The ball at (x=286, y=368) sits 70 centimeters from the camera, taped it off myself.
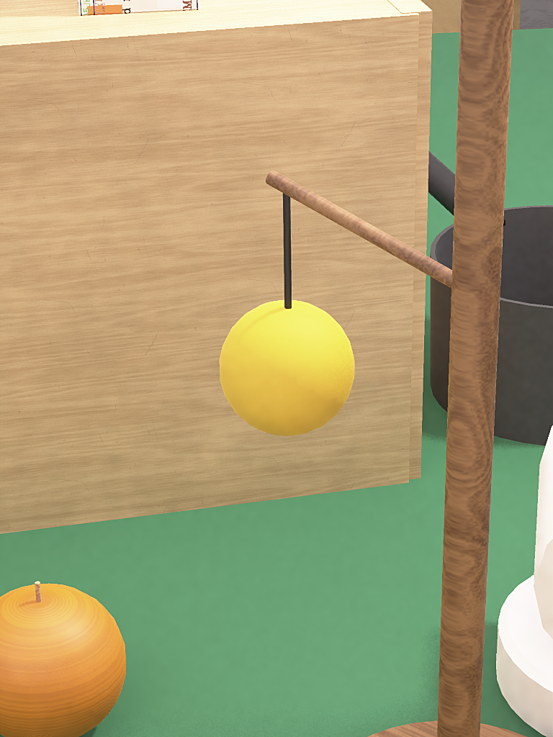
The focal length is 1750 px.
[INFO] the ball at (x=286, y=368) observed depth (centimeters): 70
